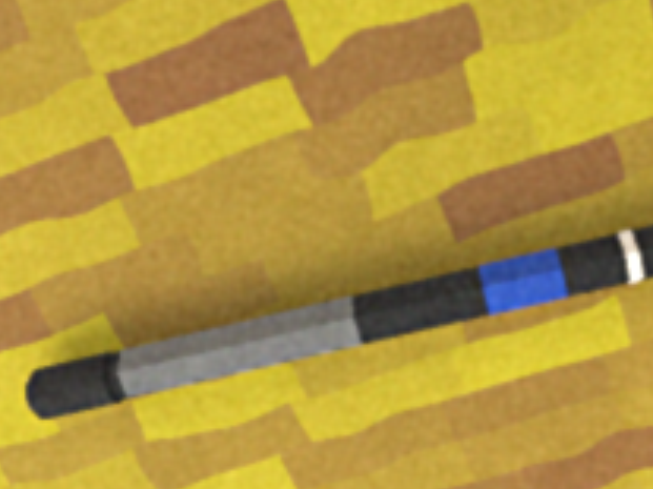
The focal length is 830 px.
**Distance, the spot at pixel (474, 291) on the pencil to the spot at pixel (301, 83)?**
41 mm

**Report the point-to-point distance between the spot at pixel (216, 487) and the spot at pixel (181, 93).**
70 mm

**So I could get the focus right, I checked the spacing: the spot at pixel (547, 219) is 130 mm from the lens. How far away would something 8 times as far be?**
1040 mm

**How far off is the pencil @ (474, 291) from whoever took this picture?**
127 mm

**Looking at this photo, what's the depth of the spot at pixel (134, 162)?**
135 mm

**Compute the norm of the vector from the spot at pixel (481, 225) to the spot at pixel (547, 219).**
11 mm

